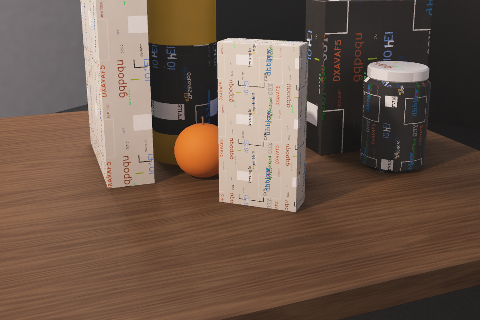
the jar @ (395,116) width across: 8 centimeters
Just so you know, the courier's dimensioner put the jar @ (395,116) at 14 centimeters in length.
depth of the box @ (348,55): 83 centimeters
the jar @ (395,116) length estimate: 14 centimeters
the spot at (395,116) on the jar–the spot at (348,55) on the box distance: 12 centimeters
